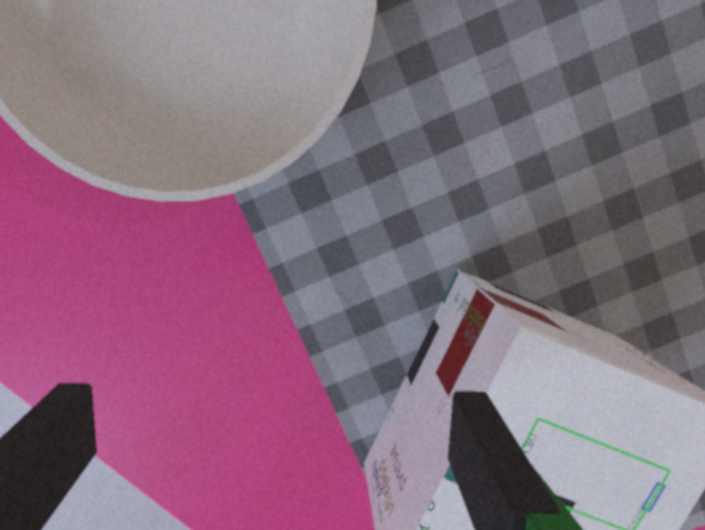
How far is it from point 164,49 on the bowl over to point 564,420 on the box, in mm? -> Approximately 166 mm.
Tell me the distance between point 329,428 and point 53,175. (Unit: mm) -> It's about 139 mm.
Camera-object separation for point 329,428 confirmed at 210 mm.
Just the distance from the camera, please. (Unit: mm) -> From what you told me, 210 mm.
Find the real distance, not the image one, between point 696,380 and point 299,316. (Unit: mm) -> I get 155 mm.
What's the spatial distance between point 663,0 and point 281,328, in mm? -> 173 mm
